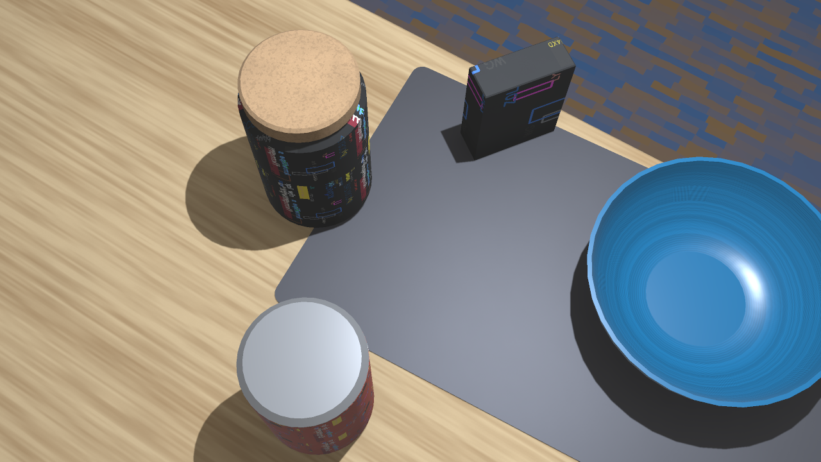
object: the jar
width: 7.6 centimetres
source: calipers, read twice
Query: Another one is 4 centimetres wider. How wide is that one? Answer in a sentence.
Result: Going by the figure you gave, it's 11.6 centimetres.
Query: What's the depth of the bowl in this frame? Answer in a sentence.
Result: Along the camera's viewing axis, the bowl is 59.3 centimetres out.
